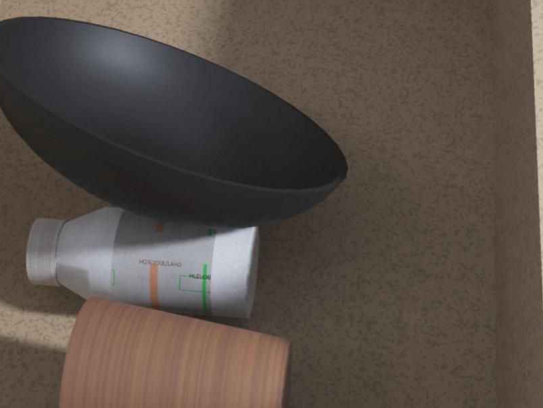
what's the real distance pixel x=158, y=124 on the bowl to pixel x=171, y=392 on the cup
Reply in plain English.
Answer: Going straight from pixel x=158, y=124 on the bowl to pixel x=171, y=392 on the cup covers 17.1 cm.
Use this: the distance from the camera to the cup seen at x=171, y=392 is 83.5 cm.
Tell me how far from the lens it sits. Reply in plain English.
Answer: Measured from the camera, the cup seen at x=171, y=392 is 83.5 cm away.
